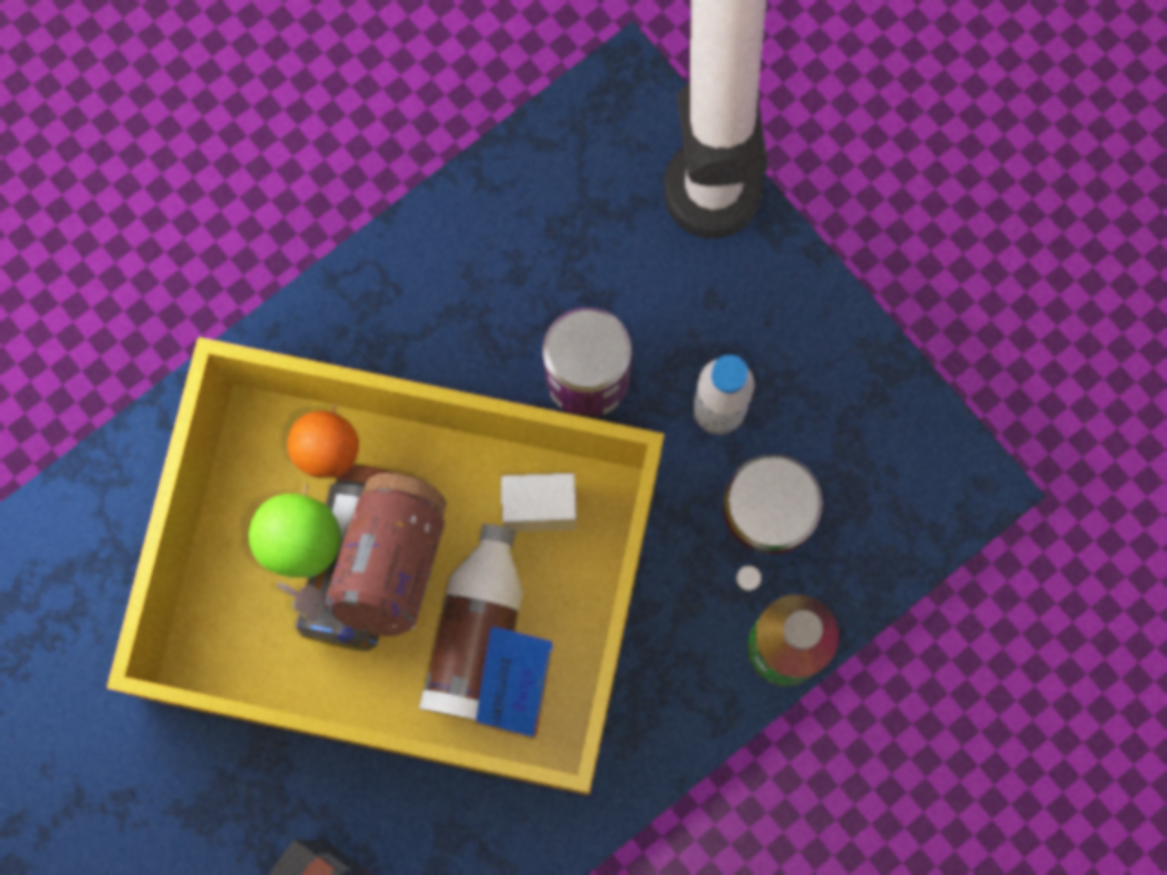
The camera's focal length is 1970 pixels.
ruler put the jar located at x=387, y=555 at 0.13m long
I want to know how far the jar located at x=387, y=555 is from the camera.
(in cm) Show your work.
Physical span ≈ 13.0 cm (as stated)
Opposite edges: (364, 631), (411, 476)
Apparent span = √((411 − 364)² + (631 − 476)²) = 162 px
Distance from the camera = focal length × physical span ÷ apparent span = 1970 × 13.0 ÷ 162 = 158.1 cm
